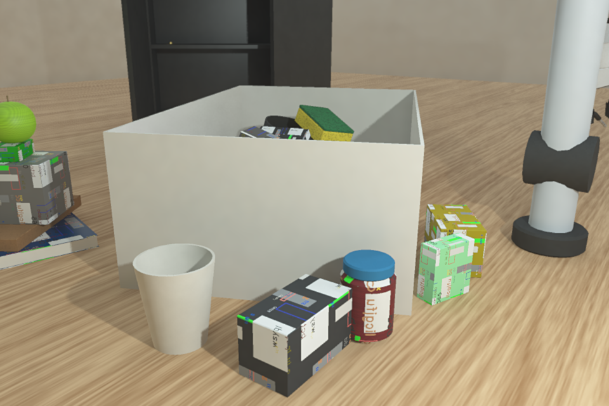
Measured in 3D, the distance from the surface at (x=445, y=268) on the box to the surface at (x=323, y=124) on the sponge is 41.6 cm.
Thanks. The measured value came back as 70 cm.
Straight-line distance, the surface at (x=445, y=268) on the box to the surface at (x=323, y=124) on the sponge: 70 cm.
